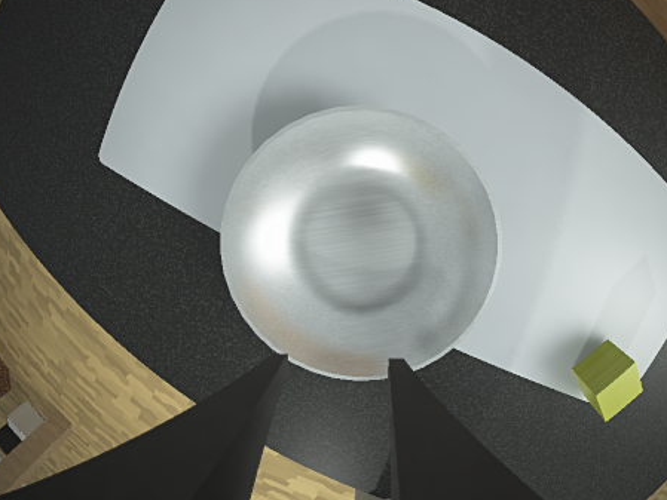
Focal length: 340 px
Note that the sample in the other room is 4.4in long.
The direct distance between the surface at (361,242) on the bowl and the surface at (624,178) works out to 8.8in.
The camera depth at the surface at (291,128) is 7.2in.
